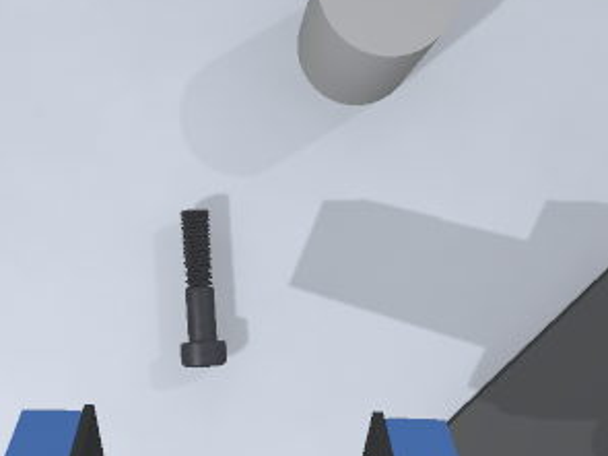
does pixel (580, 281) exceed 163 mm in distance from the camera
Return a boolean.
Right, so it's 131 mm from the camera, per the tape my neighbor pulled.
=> false
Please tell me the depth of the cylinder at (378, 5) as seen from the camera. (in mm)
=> 107
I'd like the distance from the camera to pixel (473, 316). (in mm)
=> 127
